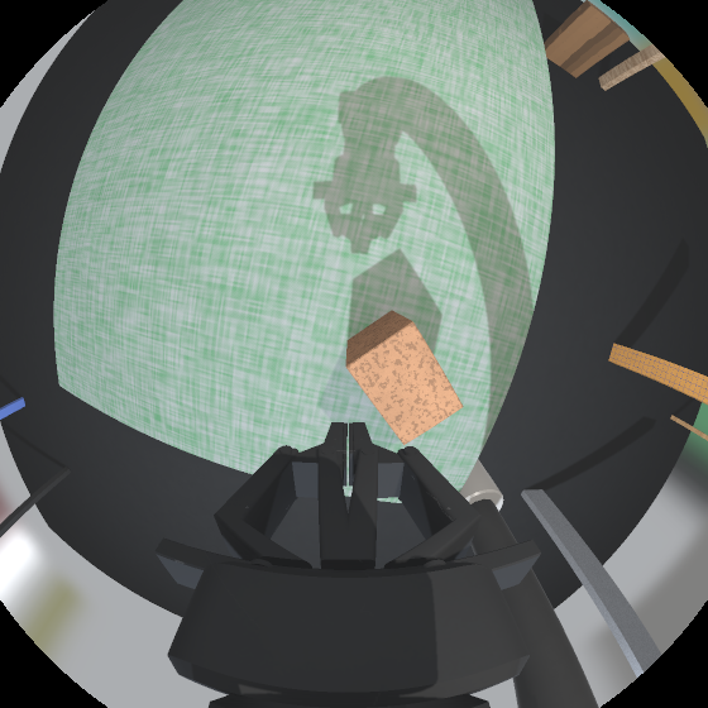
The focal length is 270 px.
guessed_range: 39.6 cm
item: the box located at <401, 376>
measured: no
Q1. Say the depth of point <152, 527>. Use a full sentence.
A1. Along the camera's viewing axis, point <152, 527> is 128.4 cm out.

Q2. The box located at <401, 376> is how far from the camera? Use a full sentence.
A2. The distance between the lens and the box located at <401, 376> is 18.6 cm.

